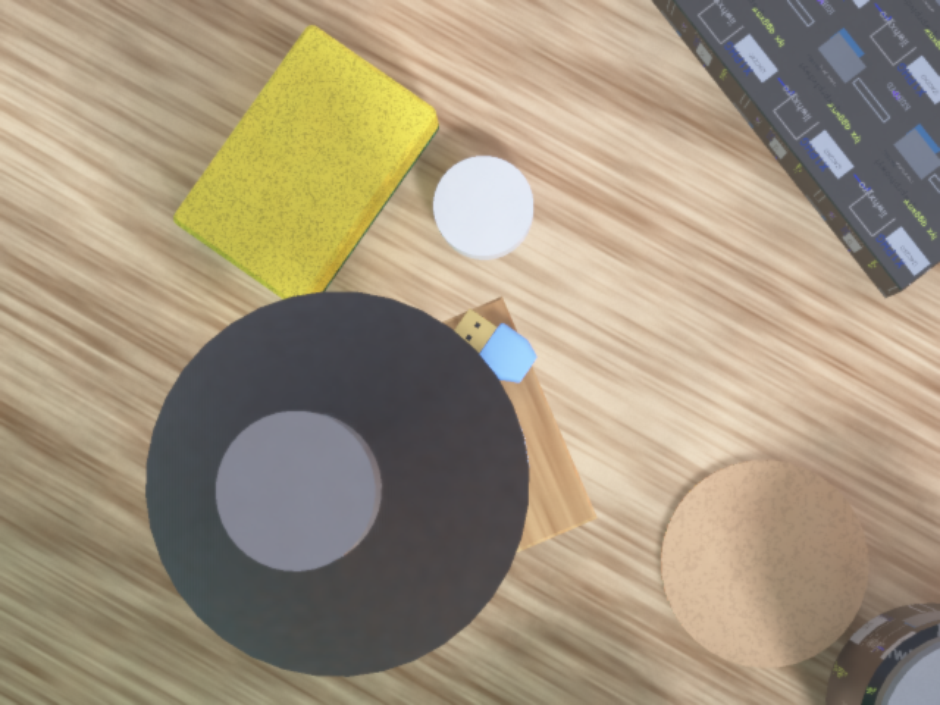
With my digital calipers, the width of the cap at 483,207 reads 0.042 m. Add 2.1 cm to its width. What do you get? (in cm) 6.3 cm
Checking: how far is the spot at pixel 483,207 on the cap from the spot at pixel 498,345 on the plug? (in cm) 17.5 cm
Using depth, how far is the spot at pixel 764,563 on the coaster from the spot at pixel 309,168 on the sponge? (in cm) 25.7 cm
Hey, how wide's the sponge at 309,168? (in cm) 7 cm
